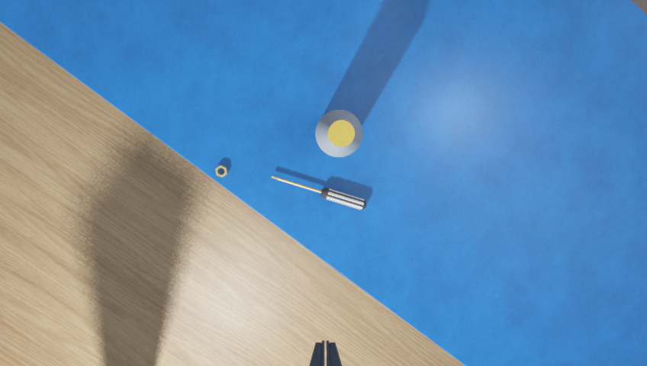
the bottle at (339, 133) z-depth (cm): 41.7
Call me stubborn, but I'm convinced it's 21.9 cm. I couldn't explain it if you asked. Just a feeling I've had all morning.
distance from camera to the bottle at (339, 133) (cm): 41.7
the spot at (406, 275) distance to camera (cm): 59.9
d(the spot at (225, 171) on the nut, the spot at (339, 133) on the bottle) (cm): 22.6
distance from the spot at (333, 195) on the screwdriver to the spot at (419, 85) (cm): 21.2
